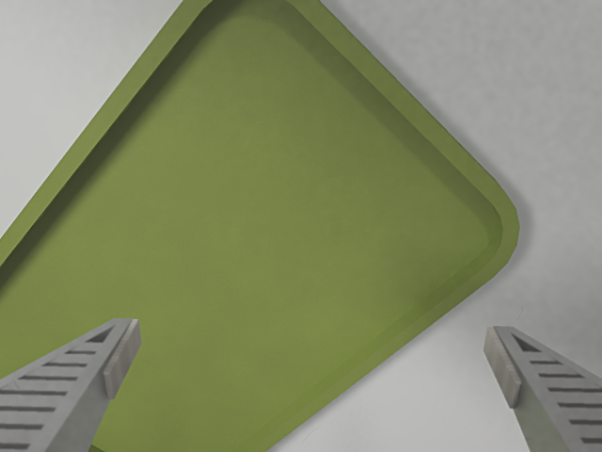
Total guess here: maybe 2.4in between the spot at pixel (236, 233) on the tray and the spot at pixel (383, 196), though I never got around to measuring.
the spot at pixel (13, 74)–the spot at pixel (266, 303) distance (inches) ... 5.5
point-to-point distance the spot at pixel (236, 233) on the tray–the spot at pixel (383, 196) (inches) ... 2.6
